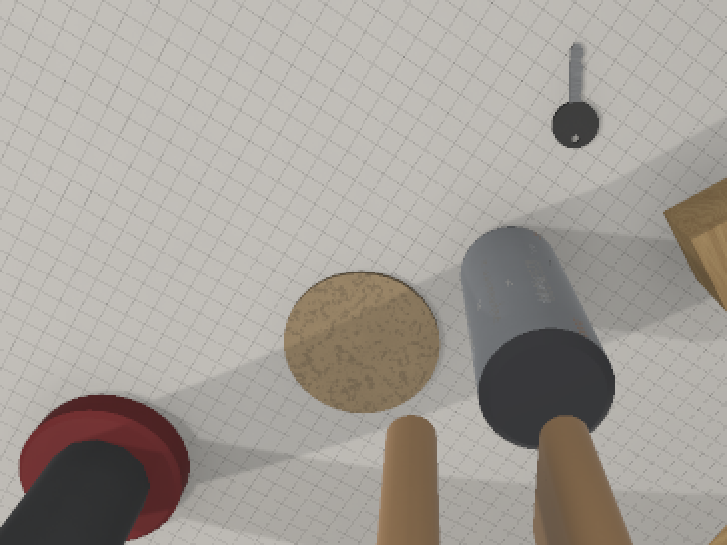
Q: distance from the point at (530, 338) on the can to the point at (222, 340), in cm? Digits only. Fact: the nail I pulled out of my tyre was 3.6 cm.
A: 21
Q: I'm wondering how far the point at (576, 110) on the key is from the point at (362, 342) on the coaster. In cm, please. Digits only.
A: 17
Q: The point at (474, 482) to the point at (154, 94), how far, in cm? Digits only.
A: 28
